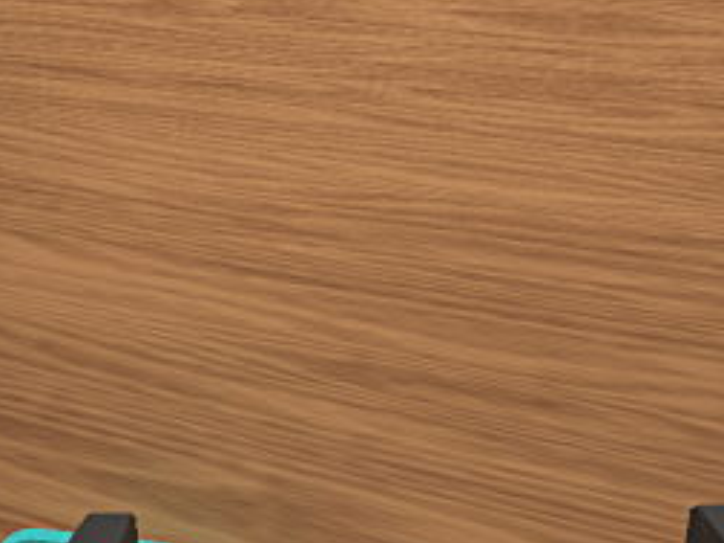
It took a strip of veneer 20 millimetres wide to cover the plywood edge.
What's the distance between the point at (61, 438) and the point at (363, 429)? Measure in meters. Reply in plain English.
Around 0.185 meters.
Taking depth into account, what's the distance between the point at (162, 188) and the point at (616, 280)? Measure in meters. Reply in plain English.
My estimate is 0.329 meters.
